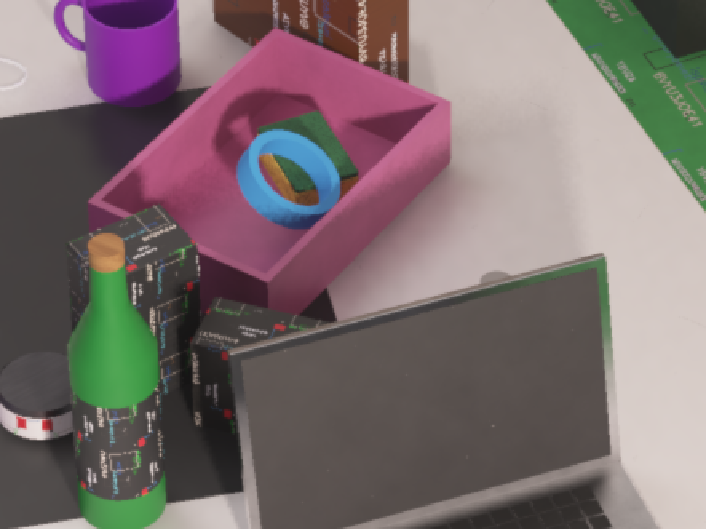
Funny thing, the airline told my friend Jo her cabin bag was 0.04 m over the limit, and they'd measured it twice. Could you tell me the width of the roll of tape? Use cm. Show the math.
Distance ≈ 422.2 cm
Edge pixels: (252, 144), (323, 215)
Span in the image = √((323 − 252)² + (215 − 144)²) = 100 px
Focal length ≈ 4610 px
Real span = distance × span in the image ÷ focal length = 422.2 × 100 ÷ 4610 = 9.2 cm
